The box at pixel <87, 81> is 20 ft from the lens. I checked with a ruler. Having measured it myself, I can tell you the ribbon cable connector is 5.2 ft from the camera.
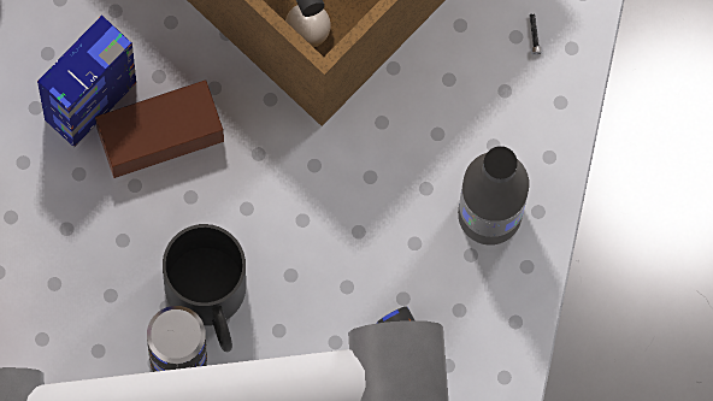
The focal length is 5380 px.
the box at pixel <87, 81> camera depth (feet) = 20
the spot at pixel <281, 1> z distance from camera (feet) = 20.8
